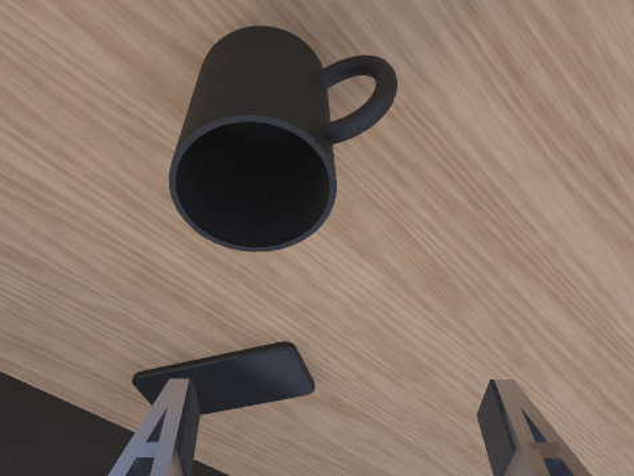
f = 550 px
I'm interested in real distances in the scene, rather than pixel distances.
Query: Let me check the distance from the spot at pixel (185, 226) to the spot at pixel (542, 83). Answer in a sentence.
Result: The segment joining the spot at pixel (185, 226) and the spot at pixel (542, 83) has a length of 24.4 cm.
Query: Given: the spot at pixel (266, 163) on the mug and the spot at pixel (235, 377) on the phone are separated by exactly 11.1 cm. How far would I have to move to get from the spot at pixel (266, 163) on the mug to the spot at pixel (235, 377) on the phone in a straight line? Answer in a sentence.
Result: As the crow flies, the spot at pixel (266, 163) on the mug to the spot at pixel (235, 377) on the phone is 11.1 cm.
